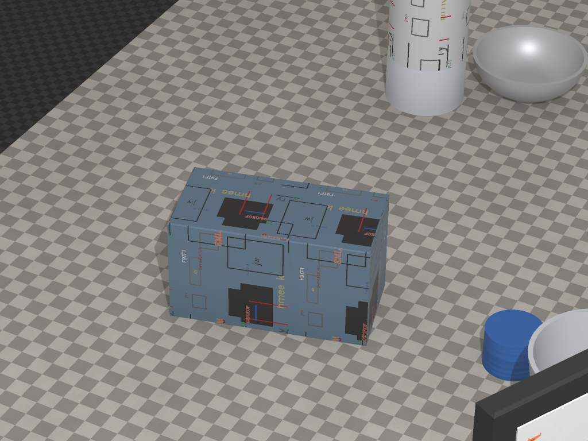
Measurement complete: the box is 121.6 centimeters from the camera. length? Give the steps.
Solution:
Distance from the camera = 121.6 cm (as stated)
Opposite edges: (167, 240), (385, 271)
Span in the image = sqrt((385 - 167)**2 + (271 - 240)**2) = 220 px
Focal length ~ 1890 px
Physical span = distance from the camera * span in the image / focal length = 121.6 * 220 / 1890 = 14.2 cm
